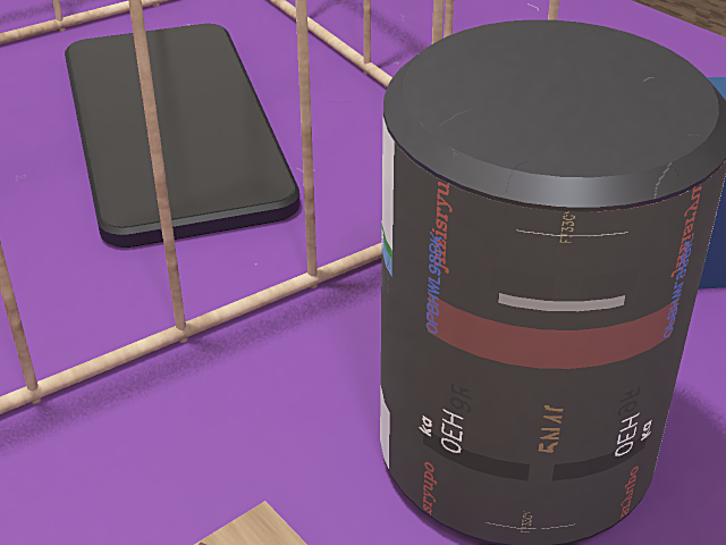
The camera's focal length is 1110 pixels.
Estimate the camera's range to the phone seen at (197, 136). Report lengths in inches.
16.2
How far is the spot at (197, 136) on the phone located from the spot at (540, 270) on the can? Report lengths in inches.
8.7
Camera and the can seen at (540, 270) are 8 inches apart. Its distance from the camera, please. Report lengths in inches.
8
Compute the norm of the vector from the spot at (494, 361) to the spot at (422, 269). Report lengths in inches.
0.9
